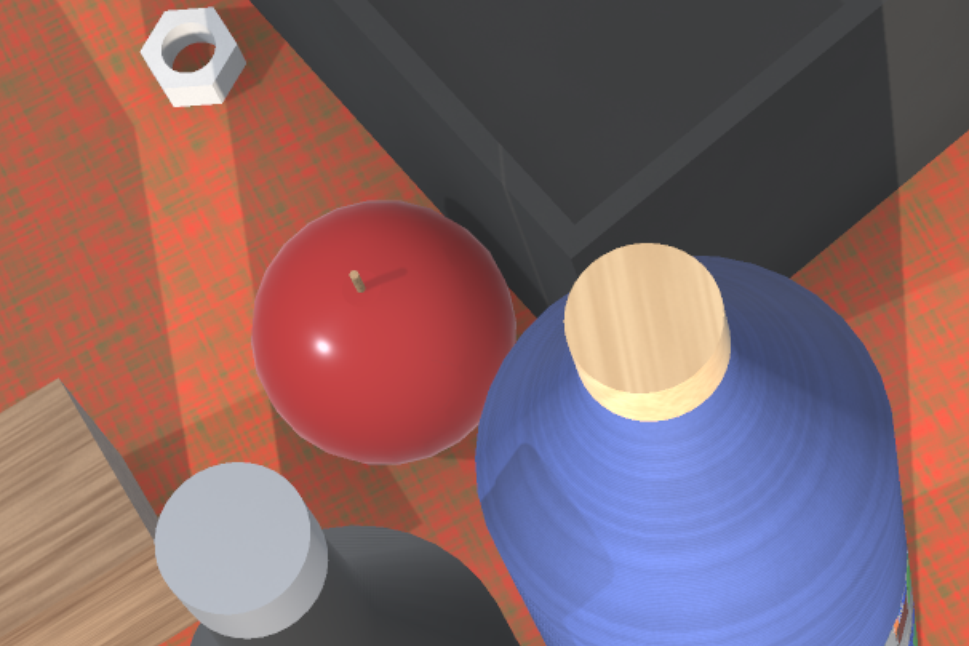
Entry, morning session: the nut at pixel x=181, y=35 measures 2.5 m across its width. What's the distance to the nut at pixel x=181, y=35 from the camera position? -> 99.1cm
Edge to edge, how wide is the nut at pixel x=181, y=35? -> That 2.5 m doesn't fit this picture. I'd estimate 2.5cm.
